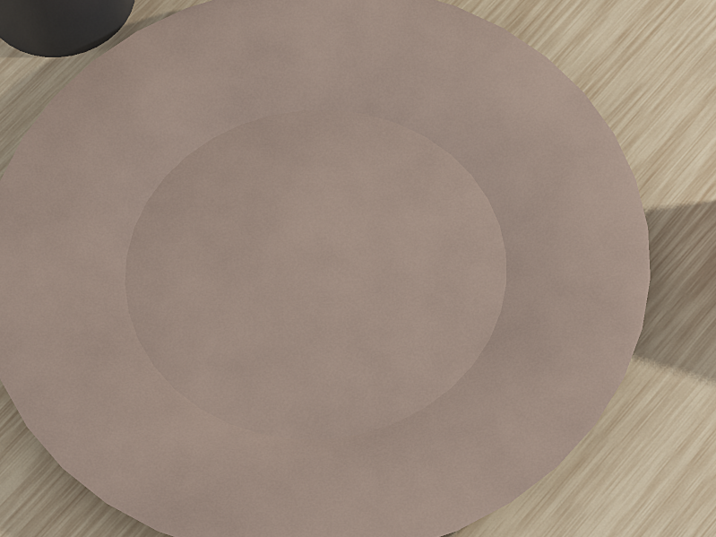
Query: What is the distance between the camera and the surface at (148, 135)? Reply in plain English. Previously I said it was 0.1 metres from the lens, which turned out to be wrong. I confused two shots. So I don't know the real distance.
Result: It's 1.058 metres away.
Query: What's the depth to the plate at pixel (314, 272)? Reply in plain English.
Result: That's 1.031 metres.
